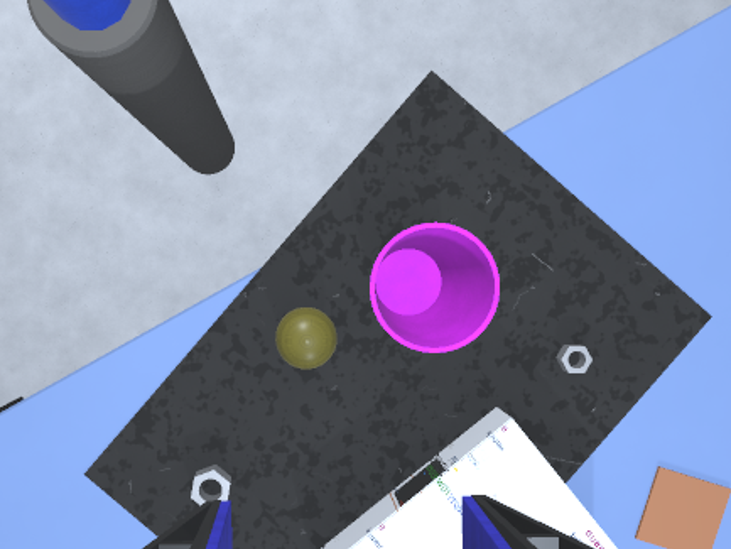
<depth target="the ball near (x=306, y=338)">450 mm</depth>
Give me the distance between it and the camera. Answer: 450 mm
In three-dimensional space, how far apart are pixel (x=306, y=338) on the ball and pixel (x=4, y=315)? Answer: 856 mm
